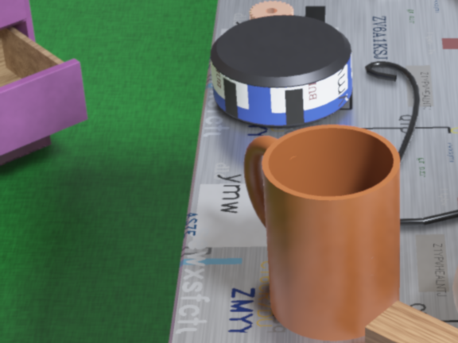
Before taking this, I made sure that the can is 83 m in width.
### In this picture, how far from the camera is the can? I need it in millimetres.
908 mm

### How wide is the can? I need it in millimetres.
83 m can't be right. It looks like about 83 mm.

